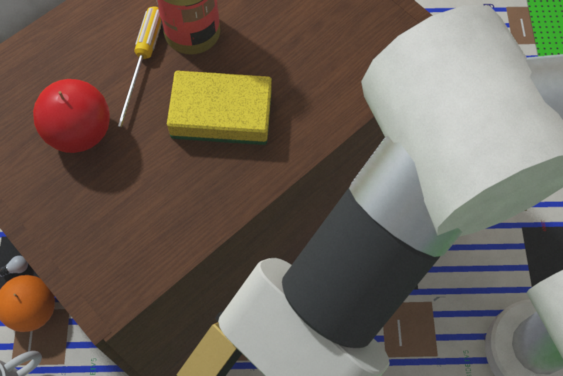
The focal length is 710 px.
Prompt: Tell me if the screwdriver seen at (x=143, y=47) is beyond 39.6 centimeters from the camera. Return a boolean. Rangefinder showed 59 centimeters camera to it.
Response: true

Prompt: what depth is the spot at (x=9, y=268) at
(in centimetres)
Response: 79.2 centimeters

